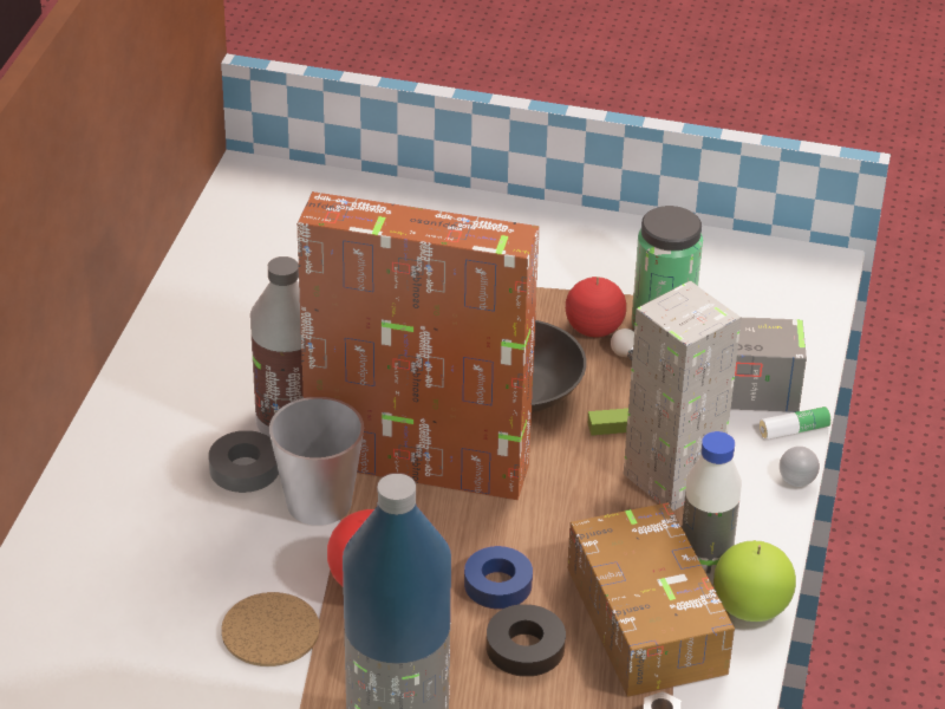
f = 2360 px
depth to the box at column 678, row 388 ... 2.19 meters
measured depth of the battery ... 2.37 meters
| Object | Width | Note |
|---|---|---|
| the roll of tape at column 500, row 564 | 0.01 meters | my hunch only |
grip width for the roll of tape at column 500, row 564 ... 0.06 meters
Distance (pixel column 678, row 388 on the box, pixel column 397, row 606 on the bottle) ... 0.43 meters
